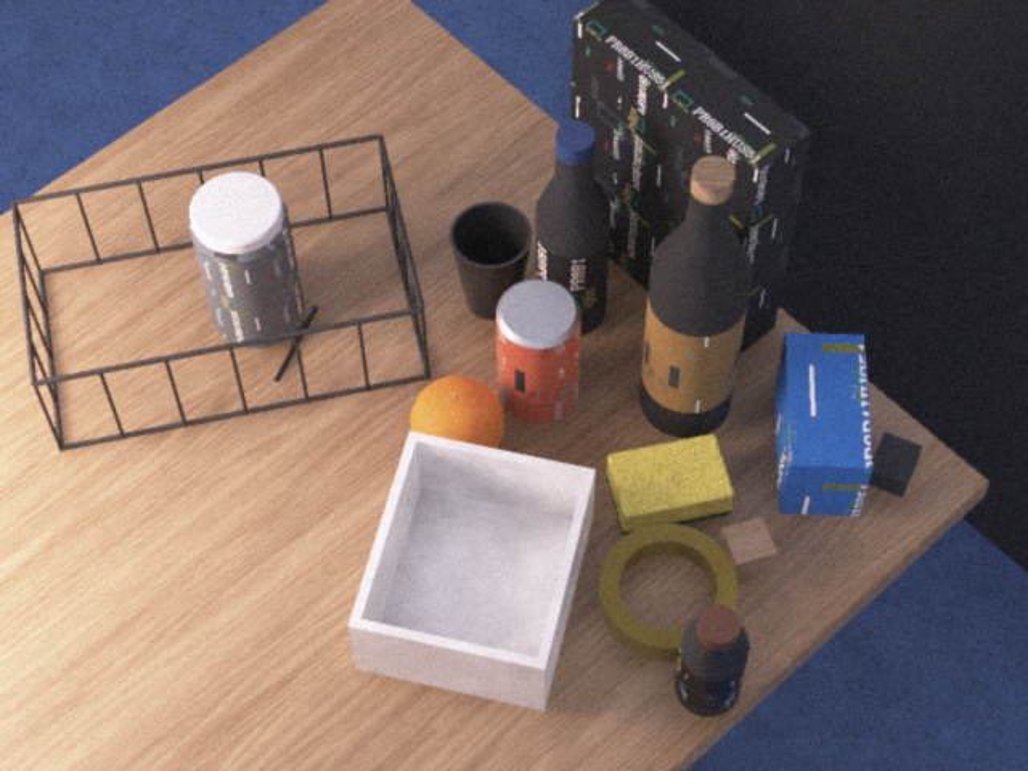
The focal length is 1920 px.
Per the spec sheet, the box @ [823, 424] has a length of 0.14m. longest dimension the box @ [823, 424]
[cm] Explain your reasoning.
Actual size ≈ 14.0 cm, as given
No estimate is needed, so the answer is 14.0 cm.
